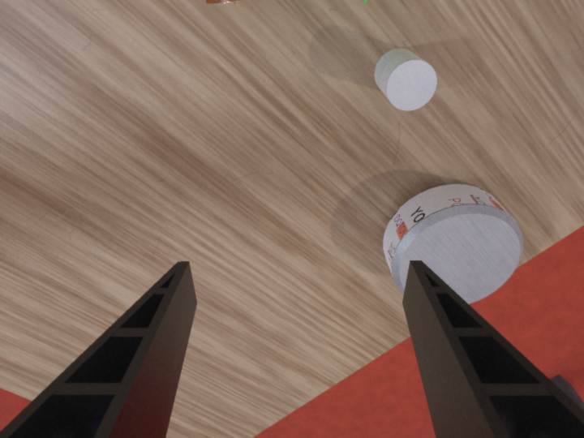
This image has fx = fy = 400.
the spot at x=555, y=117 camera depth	247 mm
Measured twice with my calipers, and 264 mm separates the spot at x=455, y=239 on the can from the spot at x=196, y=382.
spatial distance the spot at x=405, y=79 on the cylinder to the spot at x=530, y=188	135 mm
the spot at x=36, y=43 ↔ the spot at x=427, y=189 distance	244 mm
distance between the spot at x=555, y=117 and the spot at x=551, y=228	86 mm
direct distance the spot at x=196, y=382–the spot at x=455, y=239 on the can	264 mm
